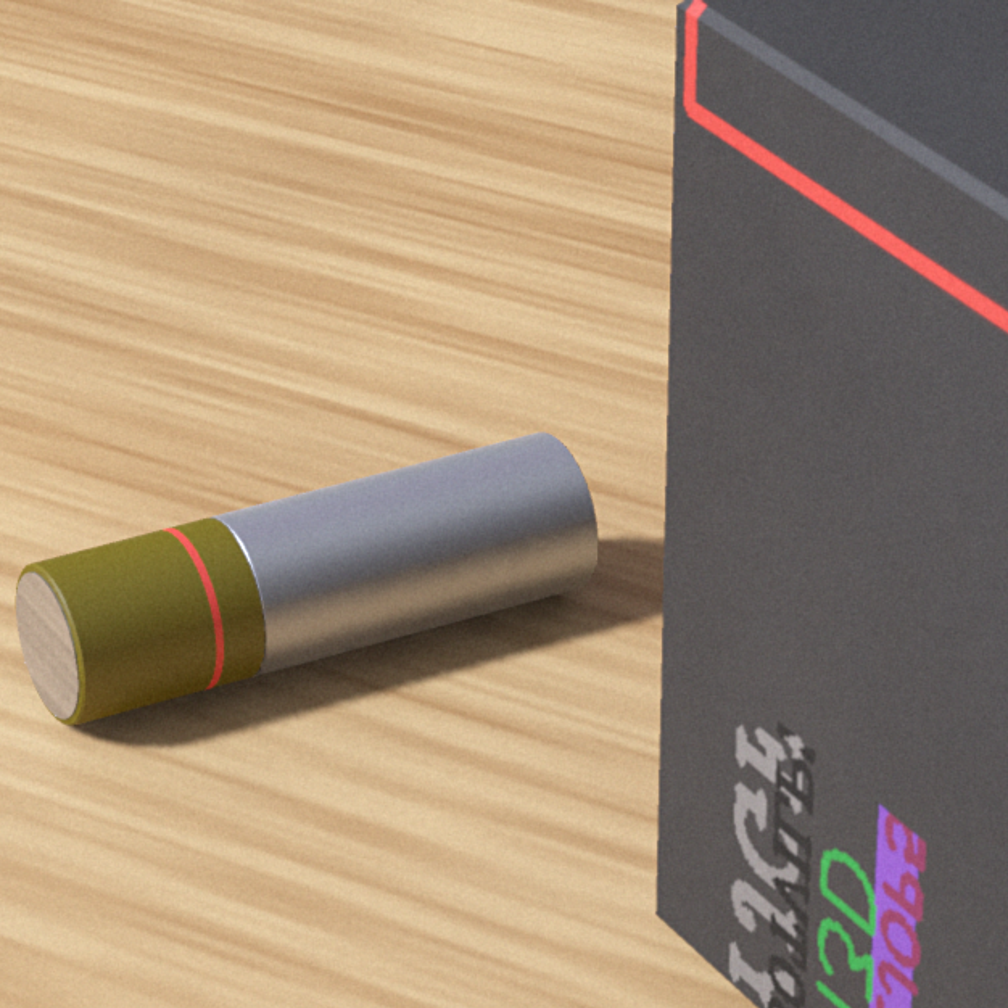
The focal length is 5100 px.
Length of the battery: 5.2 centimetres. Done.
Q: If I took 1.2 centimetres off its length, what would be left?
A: 4 centimetres
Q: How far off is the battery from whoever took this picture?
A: 43.8 centimetres
